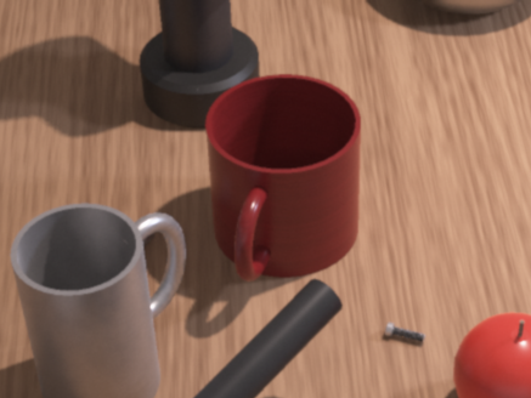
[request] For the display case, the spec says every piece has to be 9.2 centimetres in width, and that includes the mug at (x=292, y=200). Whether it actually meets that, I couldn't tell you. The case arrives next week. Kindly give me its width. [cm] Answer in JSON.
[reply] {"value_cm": 8.4}
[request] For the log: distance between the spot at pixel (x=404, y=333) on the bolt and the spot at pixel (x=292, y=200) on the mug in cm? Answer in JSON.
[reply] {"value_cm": 9.7}
